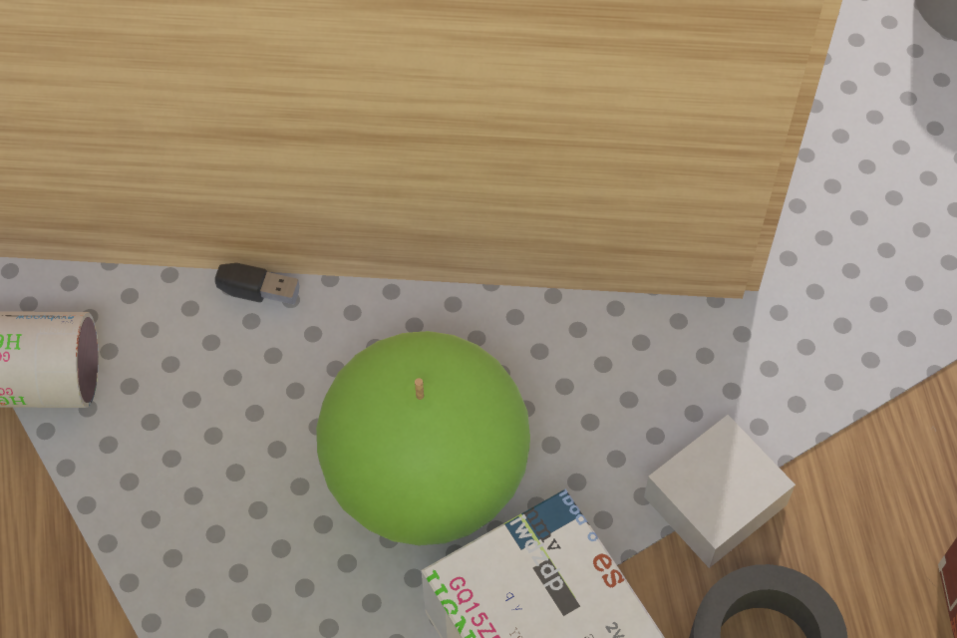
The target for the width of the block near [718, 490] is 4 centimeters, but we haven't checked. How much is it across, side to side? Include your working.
Distance: about 57.7 cm
Endpoints: (674, 530), (761, 451)
Size in pixels = sqrt((761 - 674)^2 + (530 - 451)^2) = 118 px
Focal length: about 1730 px
Physical size = distance * size in pixels / focal length = 57.7 * 118 / 1730 = 3.9 cm
